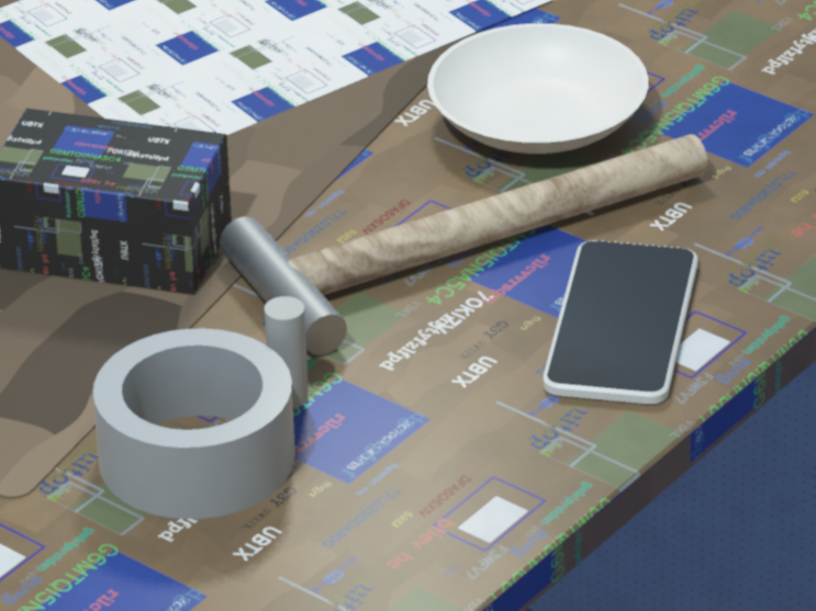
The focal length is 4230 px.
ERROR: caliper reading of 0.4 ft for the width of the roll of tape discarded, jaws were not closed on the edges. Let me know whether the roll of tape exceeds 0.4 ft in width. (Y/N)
N

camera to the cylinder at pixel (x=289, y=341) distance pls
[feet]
approx. 7.5 ft

